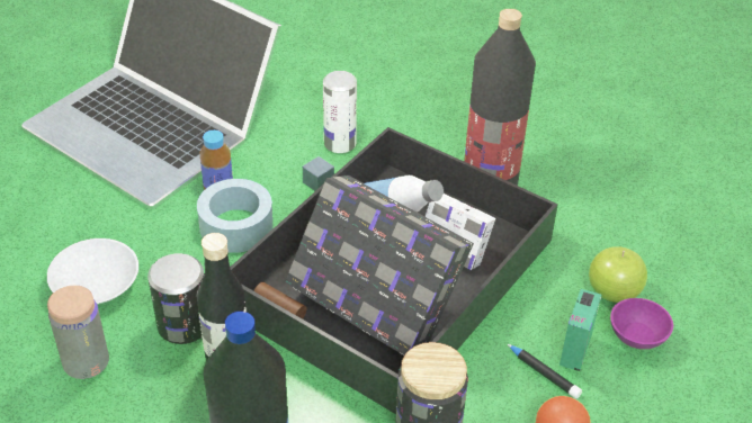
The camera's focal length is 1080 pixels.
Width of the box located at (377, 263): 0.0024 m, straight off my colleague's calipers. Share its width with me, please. That 0.0024 m doesn't fit this picture. I'd estimate 0.21 m.
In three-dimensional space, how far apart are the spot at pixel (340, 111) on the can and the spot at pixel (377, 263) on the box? 0.37 m
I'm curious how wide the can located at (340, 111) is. 0.05 m
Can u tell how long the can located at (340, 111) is 0.14 m
